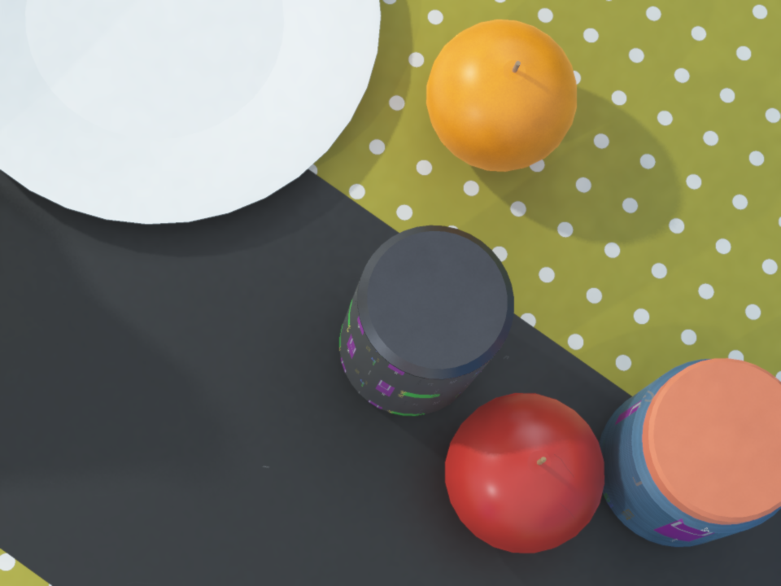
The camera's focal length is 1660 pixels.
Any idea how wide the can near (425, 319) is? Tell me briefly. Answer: The true width of the can near (425, 319) is 0.071 meters.
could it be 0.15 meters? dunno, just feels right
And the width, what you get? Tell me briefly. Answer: For the can near (425, 319), the width is 0.071 meters.
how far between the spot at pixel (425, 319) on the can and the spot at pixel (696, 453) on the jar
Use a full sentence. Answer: The spot at pixel (425, 319) on the can and the spot at pixel (696, 453) on the jar are 0.143 meters apart.
